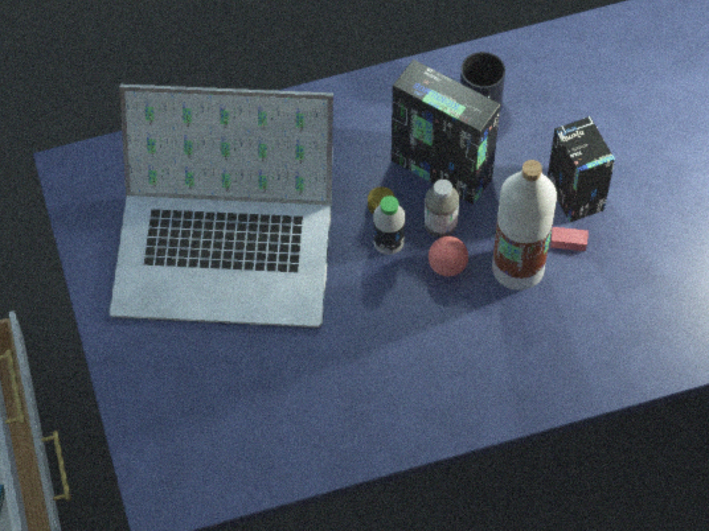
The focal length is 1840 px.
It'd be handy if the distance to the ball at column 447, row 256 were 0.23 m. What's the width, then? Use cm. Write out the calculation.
Depth ~ 306.2 cm
Edge pixels: (429, 256), (467, 256)
Apparent size = 467 - 429 = 38 px
Real size = depth * apparent size / focal length = 306.2 * 38 / 1840 = 6.3 cm
